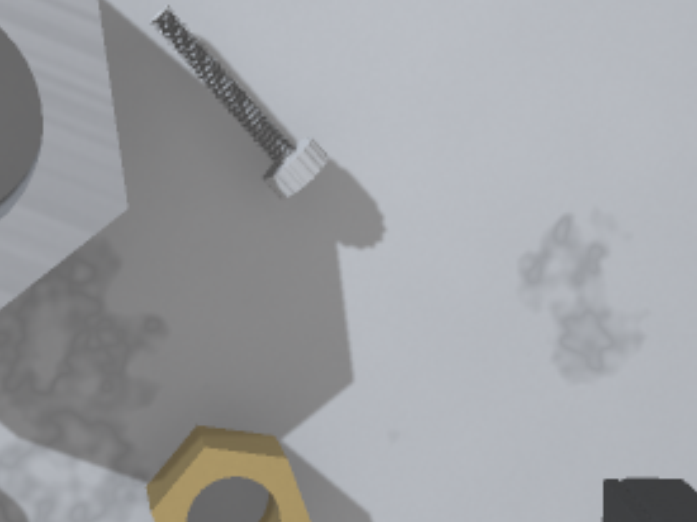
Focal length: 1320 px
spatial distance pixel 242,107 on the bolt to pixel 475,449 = 2 inches.
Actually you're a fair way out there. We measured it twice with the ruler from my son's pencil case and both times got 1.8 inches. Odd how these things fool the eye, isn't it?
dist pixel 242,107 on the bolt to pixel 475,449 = 1.8 inches.
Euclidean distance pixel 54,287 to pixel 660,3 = 2.8 inches.
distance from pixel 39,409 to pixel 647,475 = 2.6 inches.
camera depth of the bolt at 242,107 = 5.1 inches.
